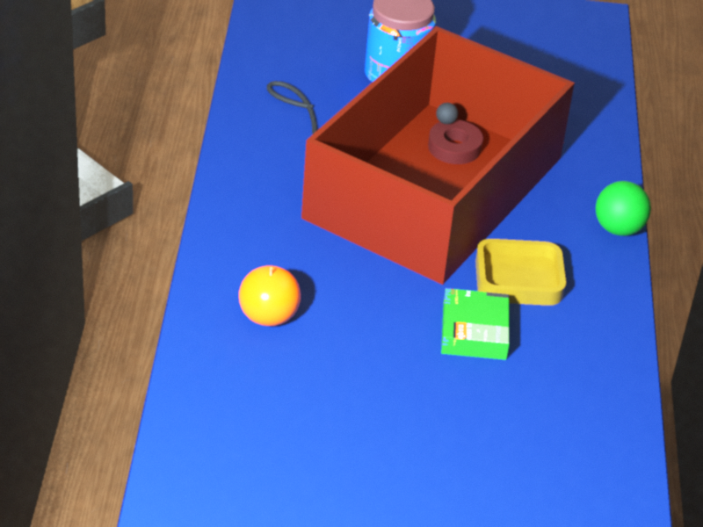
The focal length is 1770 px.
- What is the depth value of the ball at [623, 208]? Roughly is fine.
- The depth is 2.1 meters.
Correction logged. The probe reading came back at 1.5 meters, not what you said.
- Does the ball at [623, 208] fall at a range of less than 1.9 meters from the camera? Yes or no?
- yes
